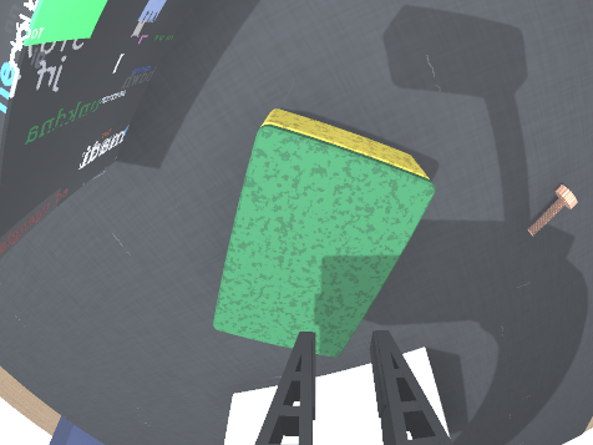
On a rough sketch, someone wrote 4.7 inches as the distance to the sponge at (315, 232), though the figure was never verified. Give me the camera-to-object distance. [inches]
Measured from the camera, the sponge at (315, 232) is 5.2 inches away.
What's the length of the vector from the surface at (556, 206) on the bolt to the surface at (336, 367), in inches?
As the crow flies, the surface at (556, 206) on the bolt to the surface at (336, 367) is 7.4 inches.
